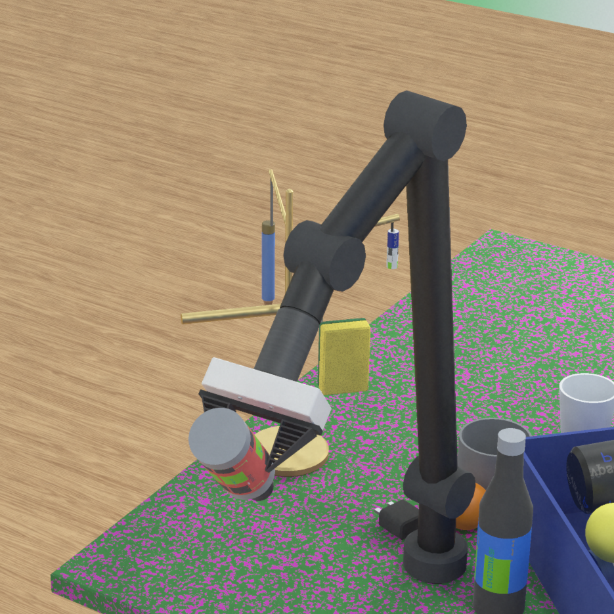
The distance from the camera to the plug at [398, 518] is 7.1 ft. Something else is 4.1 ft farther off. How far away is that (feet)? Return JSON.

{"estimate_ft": 11.2}

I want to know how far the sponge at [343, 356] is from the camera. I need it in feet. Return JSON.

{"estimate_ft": 6.8}

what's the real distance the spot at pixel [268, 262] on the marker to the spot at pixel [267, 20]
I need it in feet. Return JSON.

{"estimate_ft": 15.2}

